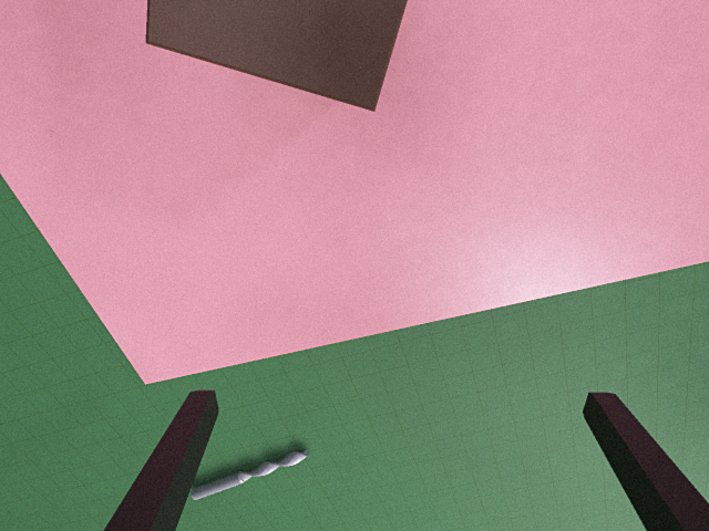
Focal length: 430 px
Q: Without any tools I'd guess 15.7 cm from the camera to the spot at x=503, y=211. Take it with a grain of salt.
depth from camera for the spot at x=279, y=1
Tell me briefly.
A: Approximately 8.7 cm.
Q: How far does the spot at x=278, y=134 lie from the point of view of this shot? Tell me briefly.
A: Roughly 16.9 cm.
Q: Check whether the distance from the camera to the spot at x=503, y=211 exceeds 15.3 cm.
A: Yes.
